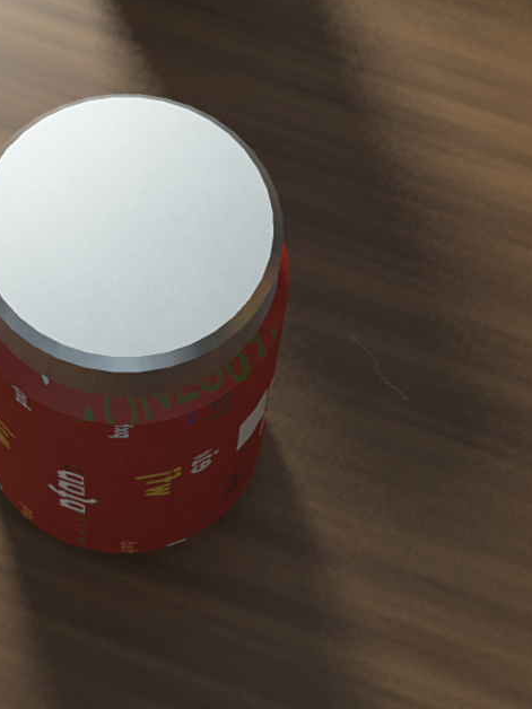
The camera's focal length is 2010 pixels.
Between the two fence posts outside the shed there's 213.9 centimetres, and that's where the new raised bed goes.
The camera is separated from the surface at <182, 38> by 49.7 centimetres.
